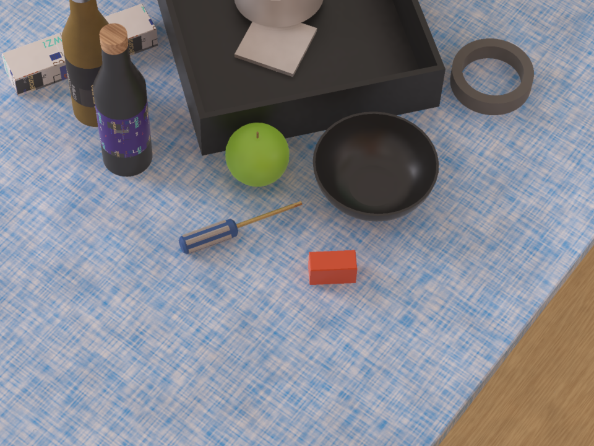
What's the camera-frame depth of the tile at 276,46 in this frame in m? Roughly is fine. 2 m
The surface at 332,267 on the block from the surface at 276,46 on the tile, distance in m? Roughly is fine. 0.3 m
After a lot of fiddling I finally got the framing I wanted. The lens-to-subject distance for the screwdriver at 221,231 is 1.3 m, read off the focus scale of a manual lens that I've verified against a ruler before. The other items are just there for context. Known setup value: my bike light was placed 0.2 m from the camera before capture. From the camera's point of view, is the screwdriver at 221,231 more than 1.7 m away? no
